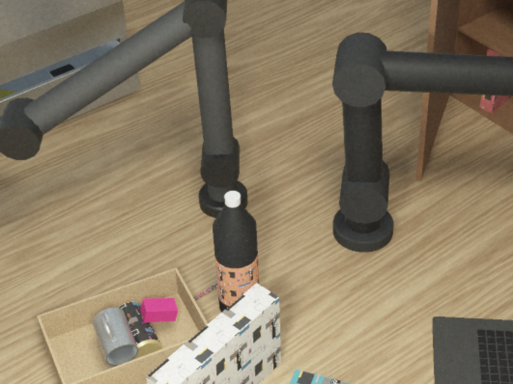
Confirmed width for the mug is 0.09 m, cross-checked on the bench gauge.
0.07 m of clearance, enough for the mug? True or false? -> false
